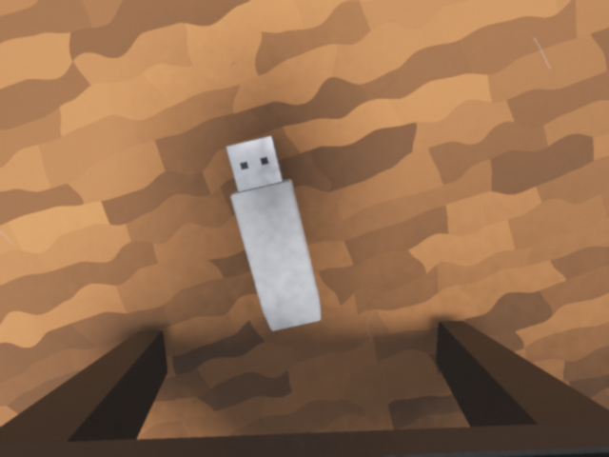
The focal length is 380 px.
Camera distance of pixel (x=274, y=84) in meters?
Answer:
0.097
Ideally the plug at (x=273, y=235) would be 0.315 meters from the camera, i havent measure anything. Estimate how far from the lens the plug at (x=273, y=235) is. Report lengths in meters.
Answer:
0.098
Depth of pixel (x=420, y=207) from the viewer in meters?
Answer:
0.105
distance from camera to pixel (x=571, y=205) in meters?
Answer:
0.106
